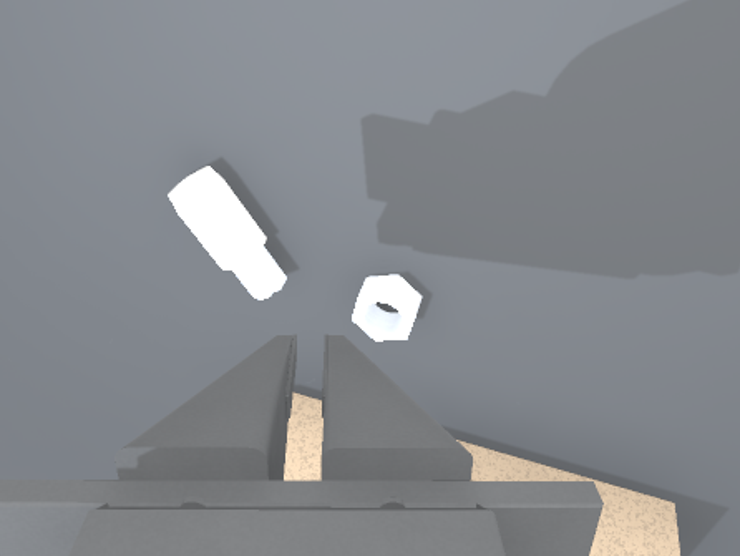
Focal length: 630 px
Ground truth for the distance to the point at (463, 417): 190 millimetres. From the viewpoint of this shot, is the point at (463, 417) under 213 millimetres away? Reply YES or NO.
YES.
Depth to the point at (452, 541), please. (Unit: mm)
80
